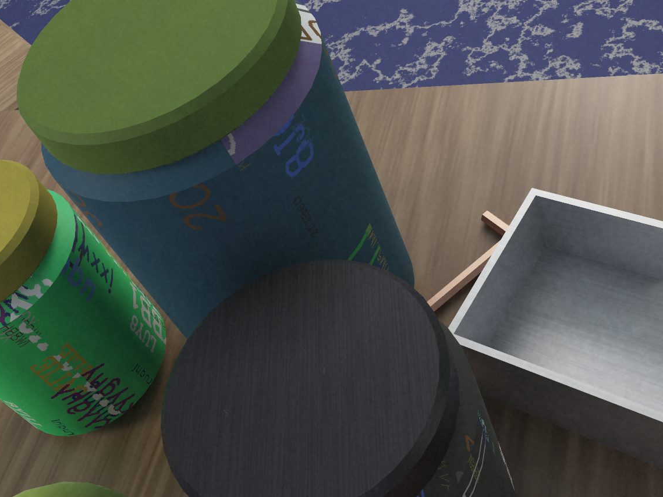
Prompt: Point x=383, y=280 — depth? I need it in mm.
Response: 210 millimetres

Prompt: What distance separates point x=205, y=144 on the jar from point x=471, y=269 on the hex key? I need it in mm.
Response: 136 millimetres

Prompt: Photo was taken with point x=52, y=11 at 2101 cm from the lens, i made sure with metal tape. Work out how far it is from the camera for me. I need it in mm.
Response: I think there's been a mix-up: it looks like 2101 millimetres, not 2101 cm.

